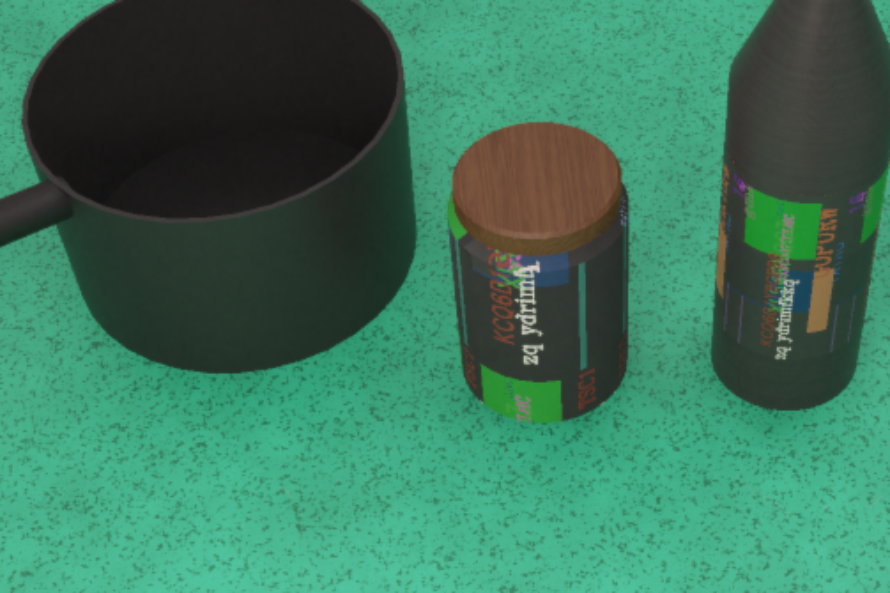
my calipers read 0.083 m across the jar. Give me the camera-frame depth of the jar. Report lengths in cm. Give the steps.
Actual size = 8.3 cm (your figure)
Edges: (453, 272), (627, 272)
Apparent size = 627 - 453 = 174 px
Focal length: about 1790 px
Depth = focal length * actual size / apparent size = 1790 * 8.3 / 174 = 85.4 cm
